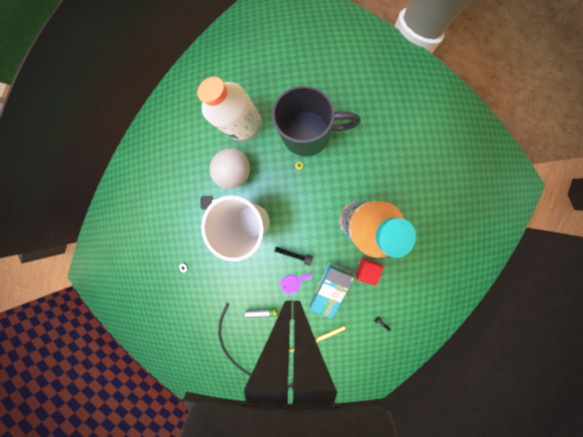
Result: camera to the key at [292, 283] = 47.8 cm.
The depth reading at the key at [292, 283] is 47.8 cm.
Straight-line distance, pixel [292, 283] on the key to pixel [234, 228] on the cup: 16.1 cm.
